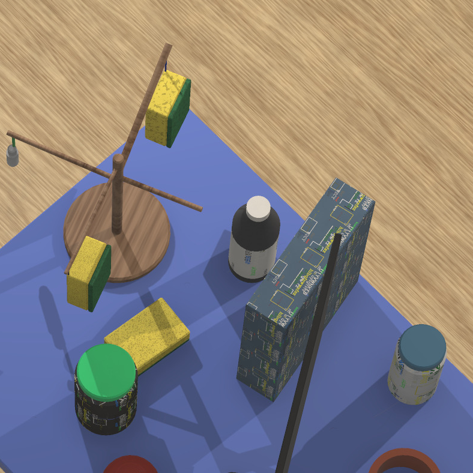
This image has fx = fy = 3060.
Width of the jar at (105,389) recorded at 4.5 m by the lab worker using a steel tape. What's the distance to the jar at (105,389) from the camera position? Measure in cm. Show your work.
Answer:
4.5 m can't be right, so I'll go by the picture.
True span ≈ 7.7 cm
Endpoints: (74, 389), (137, 389)
Span in pixels = 137 - 74 = 63 px
Distance from the camera = focal length × true span / span in pixels = 3060 × 7.7 / 63 = 374.0 cm
